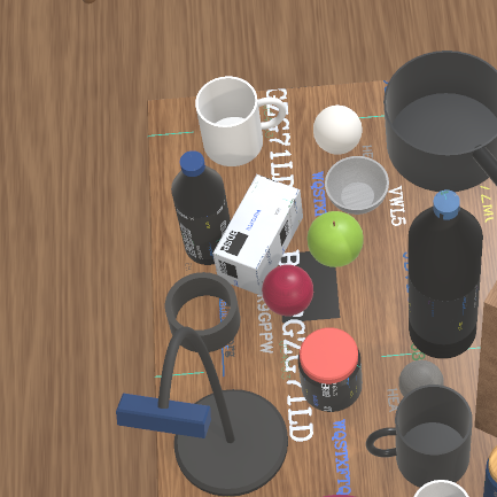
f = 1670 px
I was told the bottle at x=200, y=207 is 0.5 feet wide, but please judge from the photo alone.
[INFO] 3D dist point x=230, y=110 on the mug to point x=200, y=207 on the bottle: 0.9 feet
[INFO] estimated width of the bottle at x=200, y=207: 0.2 feet
